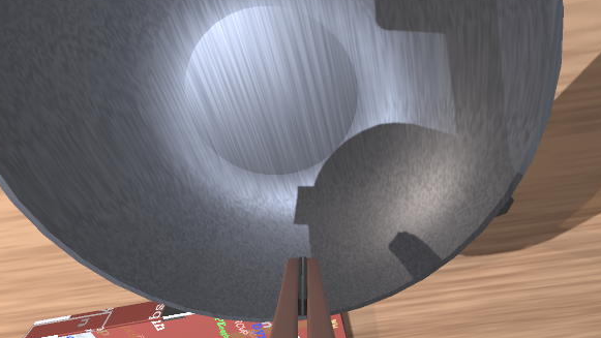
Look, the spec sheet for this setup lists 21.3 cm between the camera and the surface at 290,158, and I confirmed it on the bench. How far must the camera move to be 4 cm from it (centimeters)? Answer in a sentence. That comes to 17.3 cm.
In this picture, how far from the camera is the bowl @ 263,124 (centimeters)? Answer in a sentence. The z-distance from the camera to the bowl @ 263,124 is 20.1 cm.
